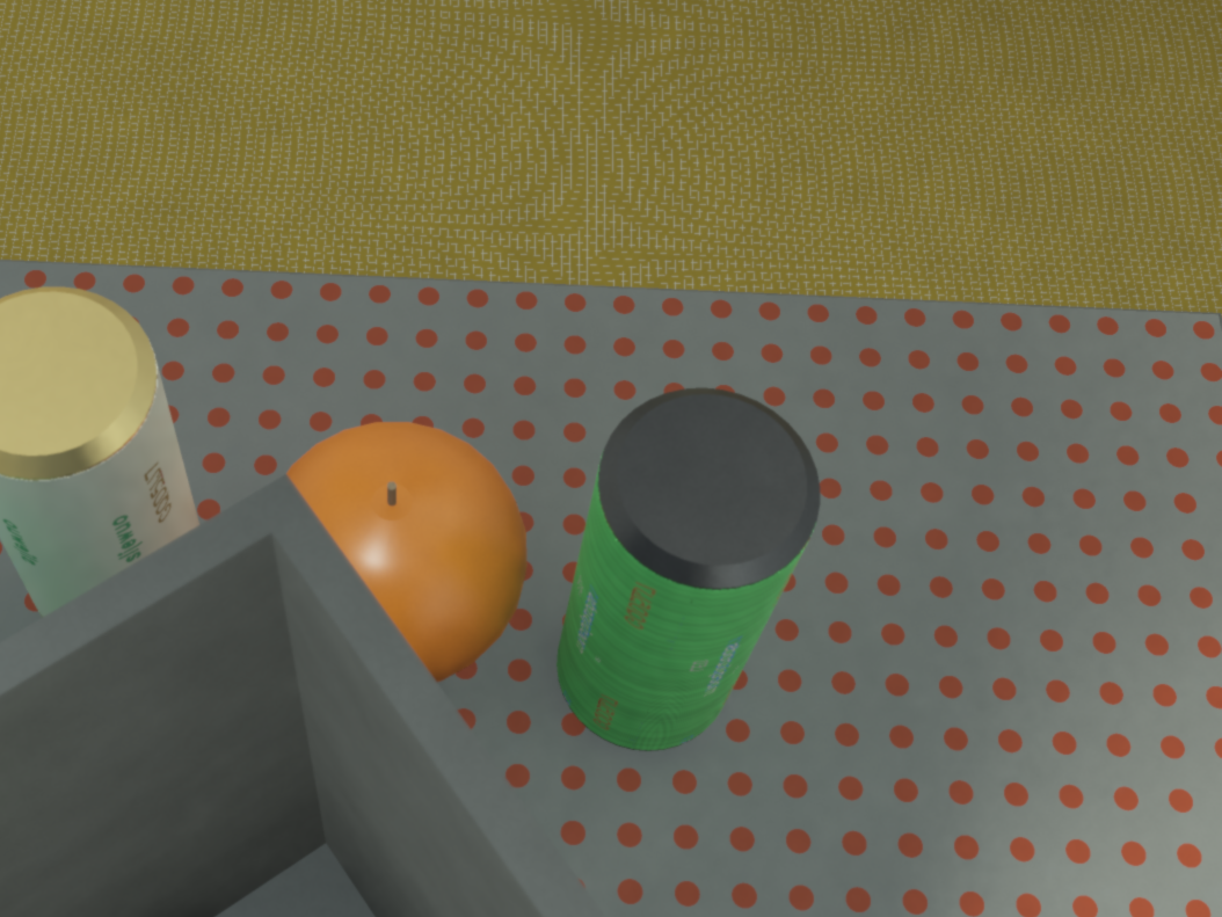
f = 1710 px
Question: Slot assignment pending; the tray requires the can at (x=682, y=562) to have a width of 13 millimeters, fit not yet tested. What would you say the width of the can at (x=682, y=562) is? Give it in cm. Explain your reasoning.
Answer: Distance from the camera ≈ 41.8 cm
Edge pixels: (586, 523), (769, 615)
Size in the image = √((769 − 586)² + (615 − 523)²) = 205 px
Physical size = distance from the camera × size in the image / focal length = 41.8 × 205 / 1710 = 5.0 cm
